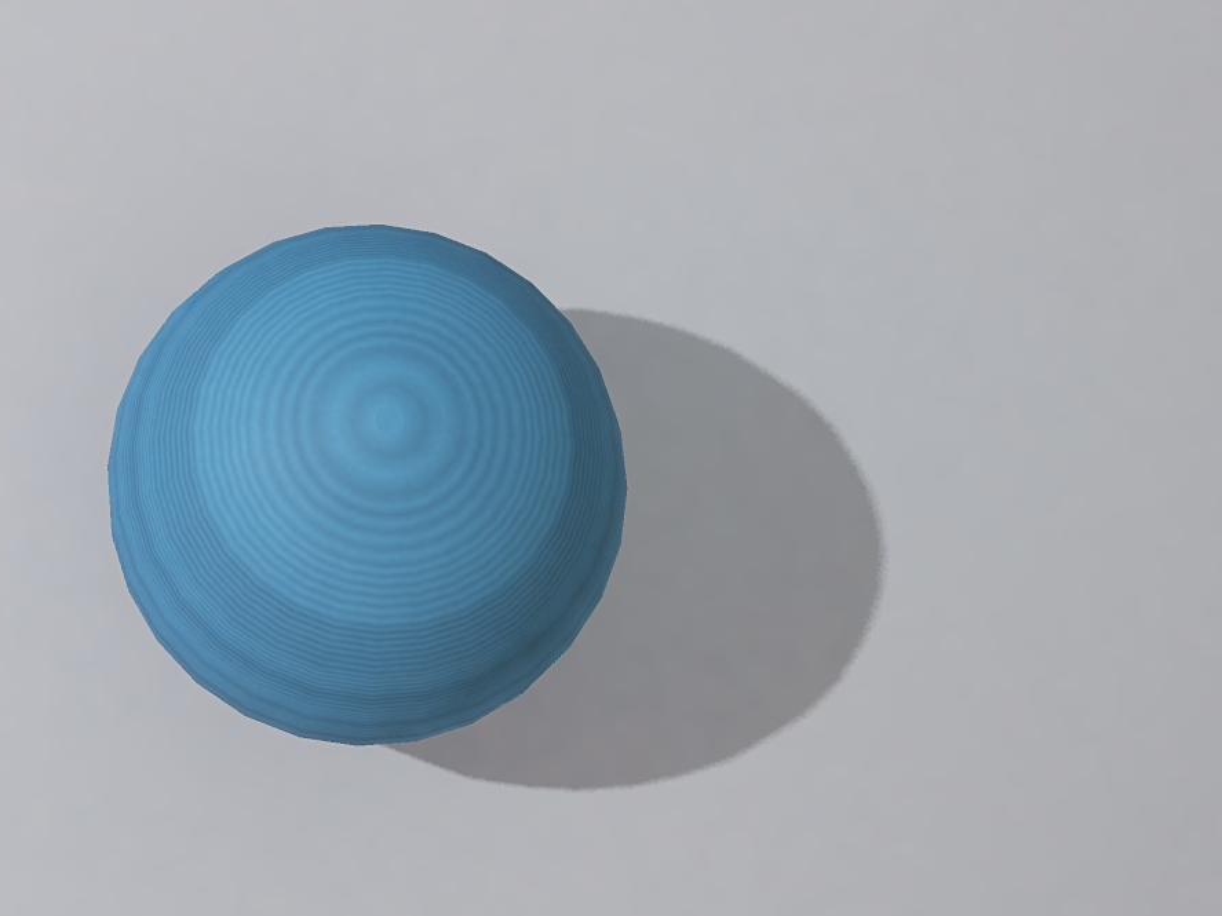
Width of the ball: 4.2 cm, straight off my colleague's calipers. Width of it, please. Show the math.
Physical span = 4.2 cm, as given
So the width is 4.2 cm.
